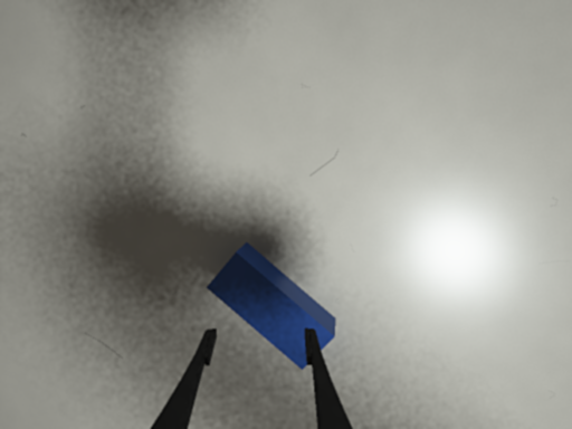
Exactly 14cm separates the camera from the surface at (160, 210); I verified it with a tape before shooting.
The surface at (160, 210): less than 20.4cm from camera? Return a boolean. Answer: True
